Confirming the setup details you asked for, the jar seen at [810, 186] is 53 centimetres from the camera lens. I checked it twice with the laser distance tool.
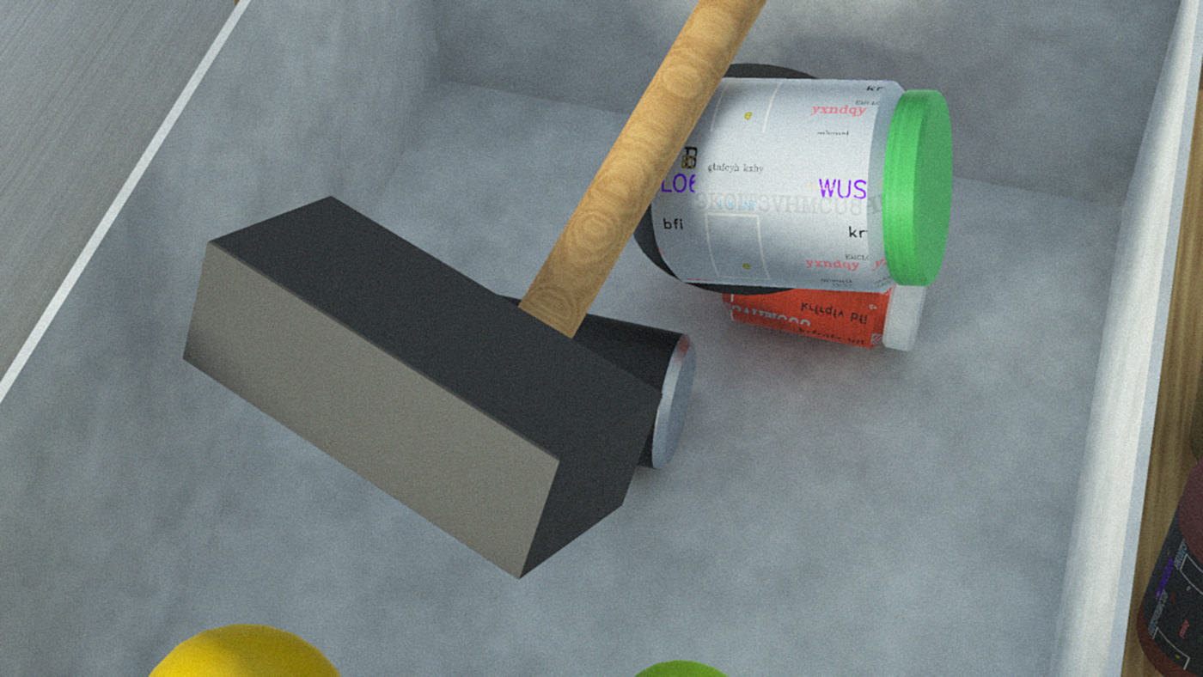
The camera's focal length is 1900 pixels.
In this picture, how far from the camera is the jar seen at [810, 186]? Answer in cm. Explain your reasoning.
Depth = 53.0 cm (your figure)
No estimate is needed, so the answer is 53.0 cm.
